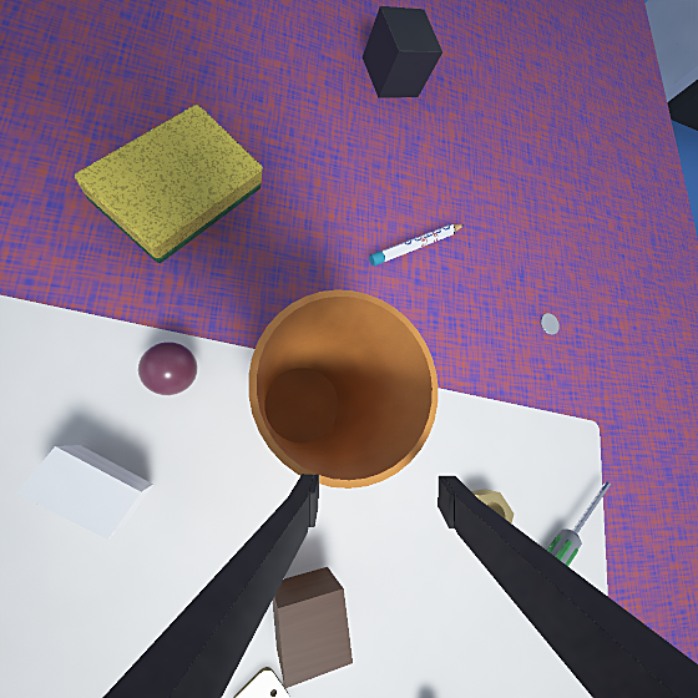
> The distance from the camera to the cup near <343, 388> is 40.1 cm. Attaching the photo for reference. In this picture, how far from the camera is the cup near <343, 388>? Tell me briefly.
The scene depth at the cup near <343, 388> is 40.1 cm.
